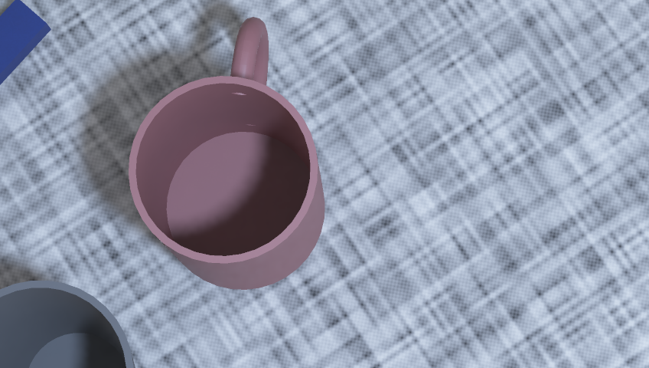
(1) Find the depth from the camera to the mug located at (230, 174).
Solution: 810 millimeters, roughly.
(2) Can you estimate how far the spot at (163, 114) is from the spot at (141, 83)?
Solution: About 111 millimeters apart.
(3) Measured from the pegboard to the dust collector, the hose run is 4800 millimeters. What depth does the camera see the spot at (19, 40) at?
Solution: Approximately 815 millimeters.
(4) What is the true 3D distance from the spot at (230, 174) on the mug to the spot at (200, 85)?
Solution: About 109 millimeters, straight-line.
